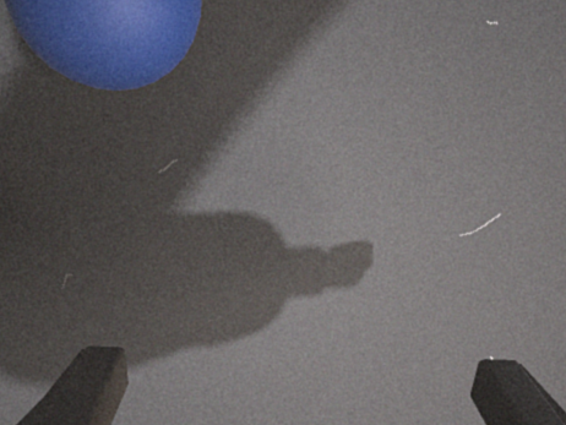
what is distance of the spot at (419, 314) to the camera 0.22 m
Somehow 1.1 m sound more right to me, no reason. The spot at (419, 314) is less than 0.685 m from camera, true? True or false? true
